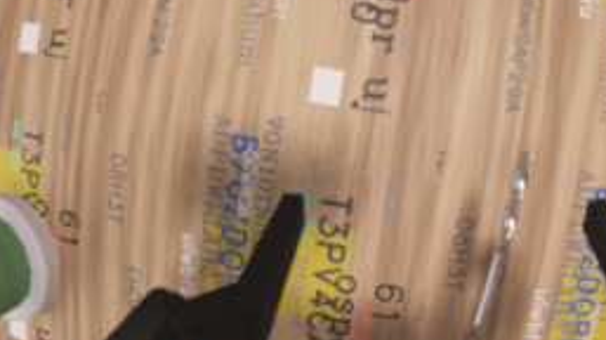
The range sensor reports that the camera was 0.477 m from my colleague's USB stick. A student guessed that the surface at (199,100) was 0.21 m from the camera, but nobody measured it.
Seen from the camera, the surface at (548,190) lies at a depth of 0.268 m.
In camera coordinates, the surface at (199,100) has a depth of 0.299 m.
